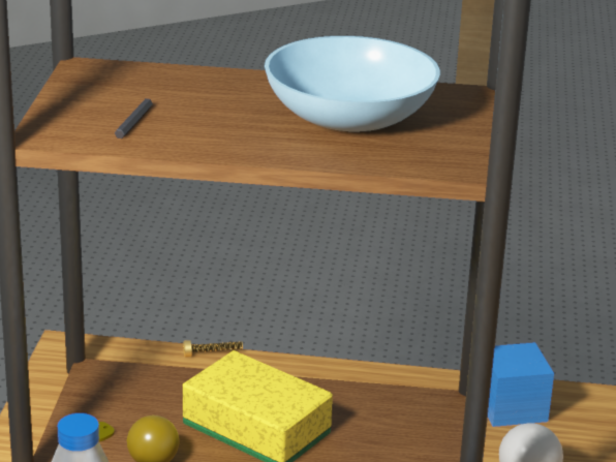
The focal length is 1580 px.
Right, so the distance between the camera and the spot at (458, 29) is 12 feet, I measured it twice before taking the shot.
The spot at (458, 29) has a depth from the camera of 12 feet.
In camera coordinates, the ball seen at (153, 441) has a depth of 3.3 feet.
